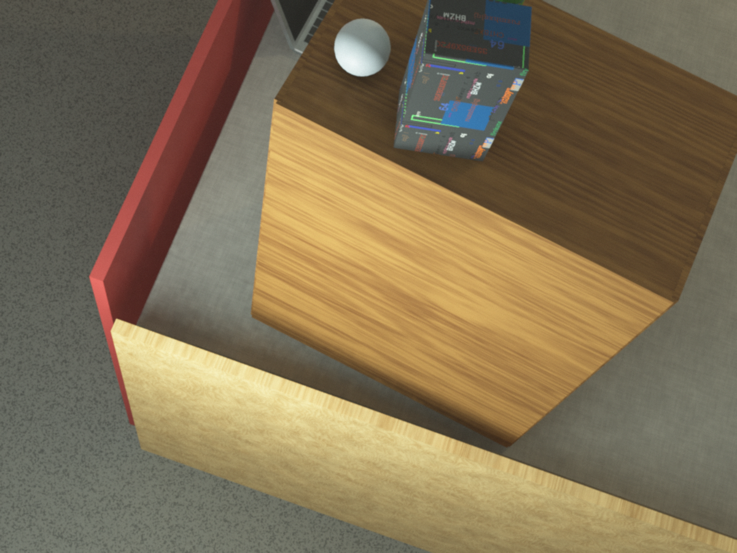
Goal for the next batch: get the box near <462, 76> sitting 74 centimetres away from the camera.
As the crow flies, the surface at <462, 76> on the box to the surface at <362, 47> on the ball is 15 centimetres.
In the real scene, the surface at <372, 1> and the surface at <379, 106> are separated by 13 centimetres, point to point.
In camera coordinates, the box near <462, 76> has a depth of 98 centimetres.
